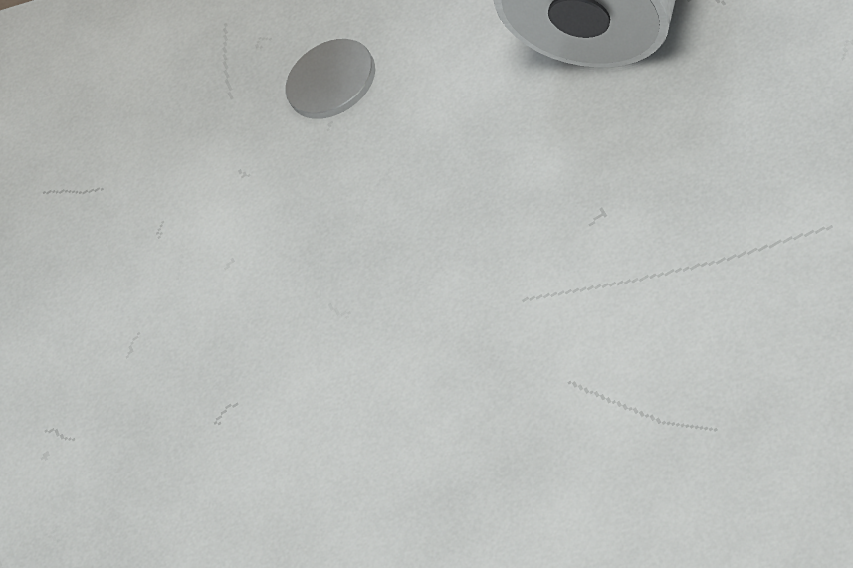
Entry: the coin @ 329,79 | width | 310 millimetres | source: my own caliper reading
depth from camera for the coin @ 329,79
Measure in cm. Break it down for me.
310 millimetres can't be right, so I'll go by the picture.
True span ≈ 1.9 cm
Endpoints: (290, 105), (370, 52)
Span in the image = √((370 − 290)² + (105 − 52)²) = 96 px
Focal length ≈ 2980 px
Distance = focal length × true span ÷ span in the image = 2980 × 1.9 ÷ 96 = 59.0 cm
